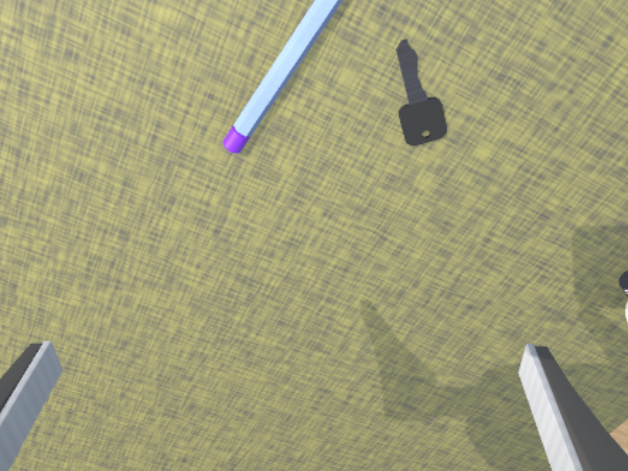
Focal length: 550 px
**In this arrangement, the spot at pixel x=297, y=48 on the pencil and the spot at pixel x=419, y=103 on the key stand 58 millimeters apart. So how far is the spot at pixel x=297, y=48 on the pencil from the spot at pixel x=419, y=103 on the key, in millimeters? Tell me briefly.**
58 mm

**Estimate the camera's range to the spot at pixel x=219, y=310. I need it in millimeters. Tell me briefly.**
The camera is 310 mm from the spot at pixel x=219, y=310.

